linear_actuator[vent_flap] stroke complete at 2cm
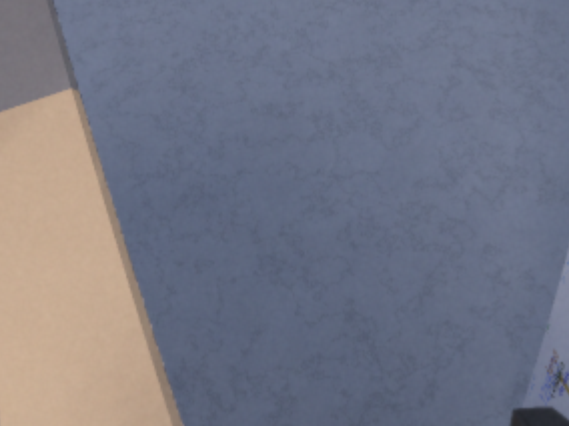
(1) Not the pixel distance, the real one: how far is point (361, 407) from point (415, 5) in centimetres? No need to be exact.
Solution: 89
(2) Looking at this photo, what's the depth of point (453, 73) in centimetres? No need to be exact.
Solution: 157
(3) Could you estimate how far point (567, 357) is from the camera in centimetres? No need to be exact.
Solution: 80
